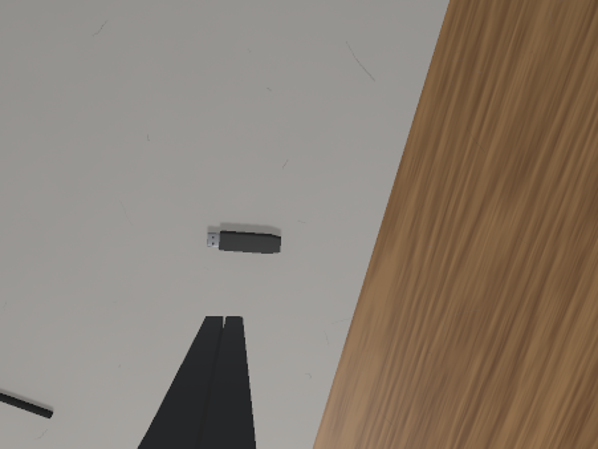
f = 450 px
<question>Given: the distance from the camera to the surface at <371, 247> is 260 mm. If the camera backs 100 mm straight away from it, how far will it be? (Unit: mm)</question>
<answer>360</answer>
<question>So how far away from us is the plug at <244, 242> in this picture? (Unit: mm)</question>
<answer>250</answer>
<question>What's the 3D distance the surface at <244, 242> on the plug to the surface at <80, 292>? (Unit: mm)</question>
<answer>104</answer>
